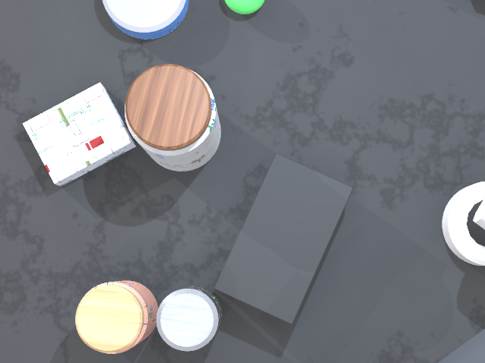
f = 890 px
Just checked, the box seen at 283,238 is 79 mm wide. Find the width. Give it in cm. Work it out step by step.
Physical span ≈ 7.9 cm (given)
Answer: 7.9 cm
